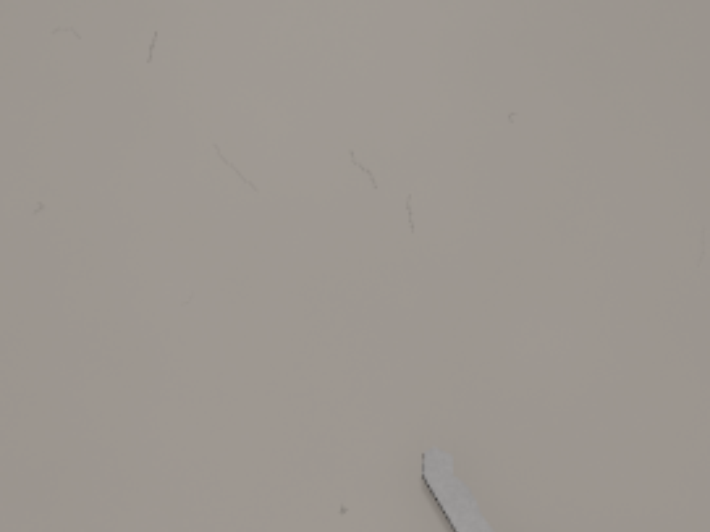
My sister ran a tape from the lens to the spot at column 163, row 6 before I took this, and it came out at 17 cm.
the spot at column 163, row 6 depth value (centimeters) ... 17
